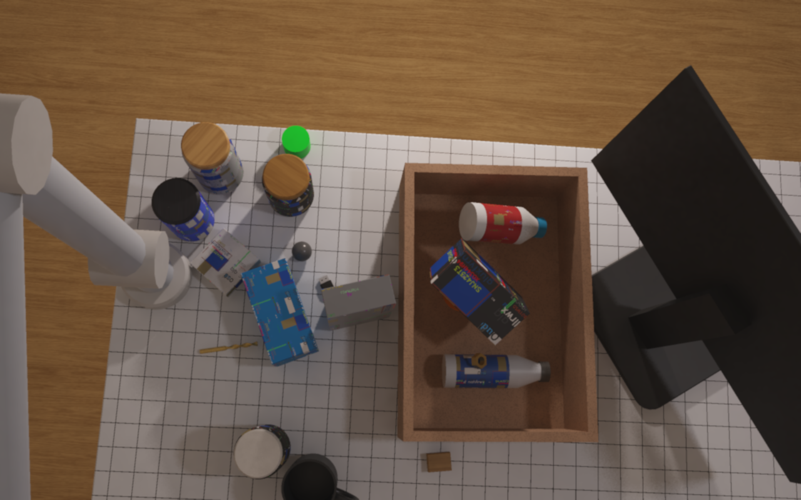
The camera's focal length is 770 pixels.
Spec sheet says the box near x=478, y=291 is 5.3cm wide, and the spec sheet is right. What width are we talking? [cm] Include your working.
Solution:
Physical size ≈ 5.3 cm (as stated)
Answer: 5.3 cm
